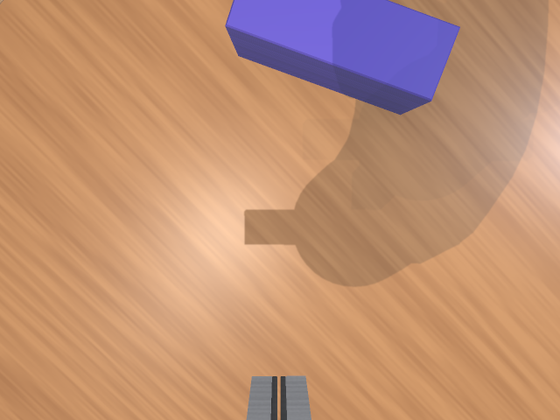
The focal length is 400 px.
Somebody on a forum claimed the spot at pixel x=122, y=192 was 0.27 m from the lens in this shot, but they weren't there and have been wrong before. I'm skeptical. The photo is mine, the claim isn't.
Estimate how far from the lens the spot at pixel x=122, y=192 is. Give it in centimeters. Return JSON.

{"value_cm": 23.8}

